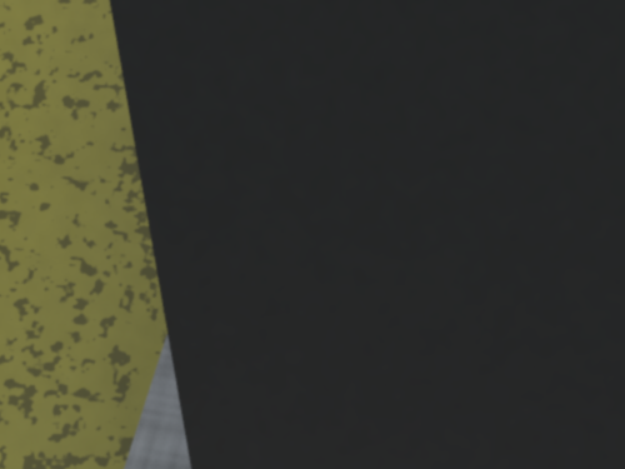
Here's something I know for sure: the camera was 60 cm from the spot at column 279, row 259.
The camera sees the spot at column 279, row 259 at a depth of 60 cm.
